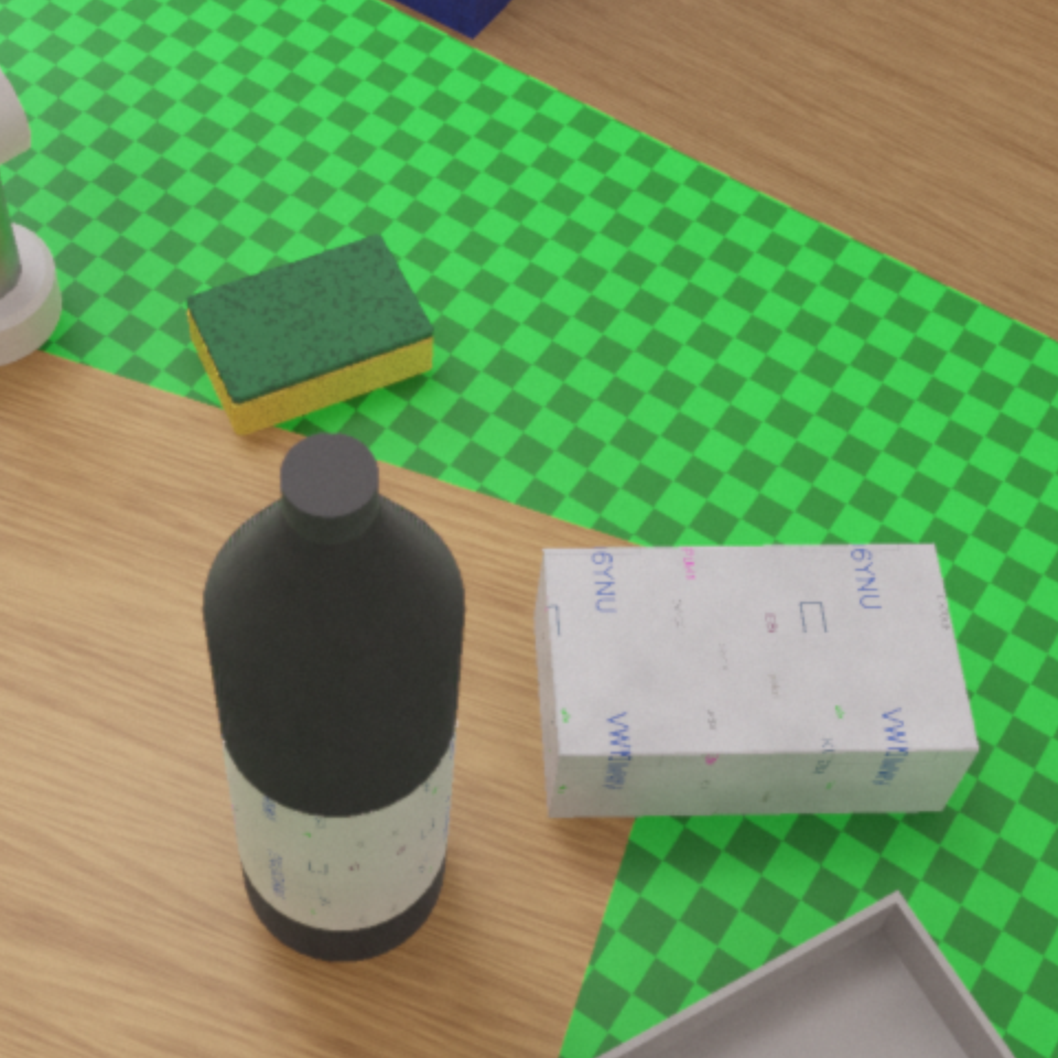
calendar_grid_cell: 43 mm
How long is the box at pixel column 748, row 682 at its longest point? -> ~180 mm
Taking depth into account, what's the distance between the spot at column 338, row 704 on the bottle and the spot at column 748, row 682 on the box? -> ~260 mm
